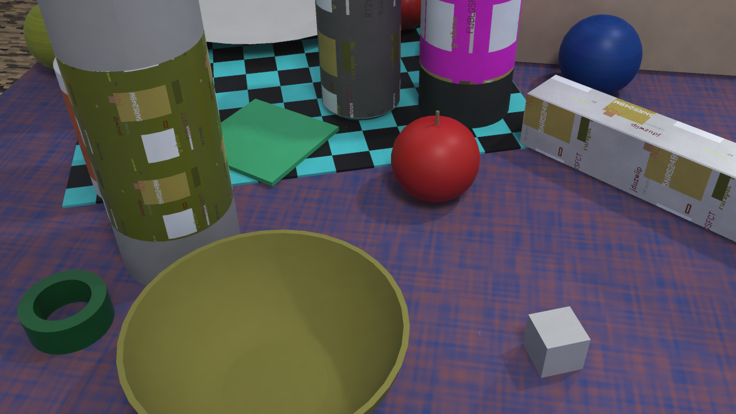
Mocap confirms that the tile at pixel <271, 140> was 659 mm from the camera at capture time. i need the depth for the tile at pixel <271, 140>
659 mm
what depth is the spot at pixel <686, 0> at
706 mm
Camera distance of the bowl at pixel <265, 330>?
480 mm
